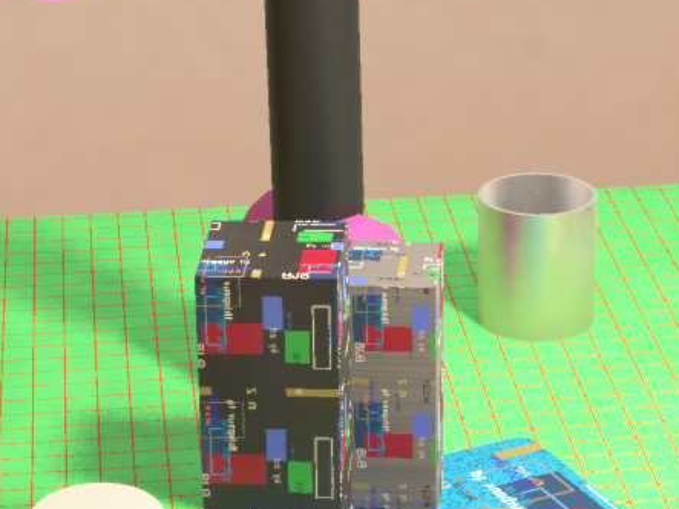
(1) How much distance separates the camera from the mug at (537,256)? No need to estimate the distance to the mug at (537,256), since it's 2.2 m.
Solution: 2.2 m.
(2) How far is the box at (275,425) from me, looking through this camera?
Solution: The camera is 1.73 m from the box at (275,425).
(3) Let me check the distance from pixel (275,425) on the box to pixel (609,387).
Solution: It comes to 0.49 m.
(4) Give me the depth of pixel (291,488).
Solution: It's 1.75 m away.
